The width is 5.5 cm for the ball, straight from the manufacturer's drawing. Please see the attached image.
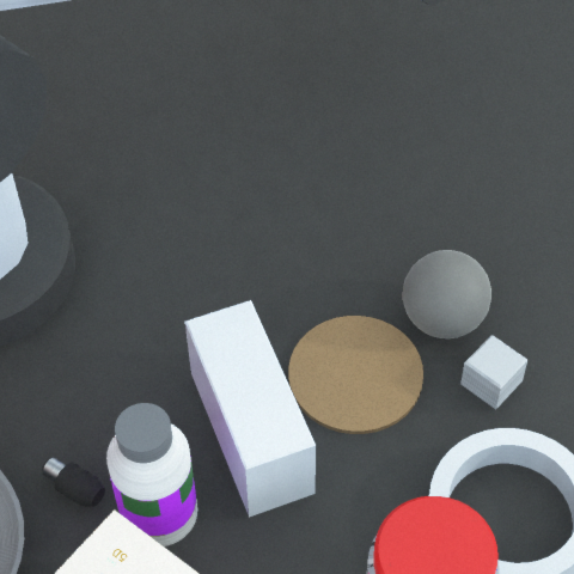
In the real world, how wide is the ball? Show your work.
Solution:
Real size ≈ 5.5 cm (from the question)
No estimate is needed, so the answer is 5.5 cm.
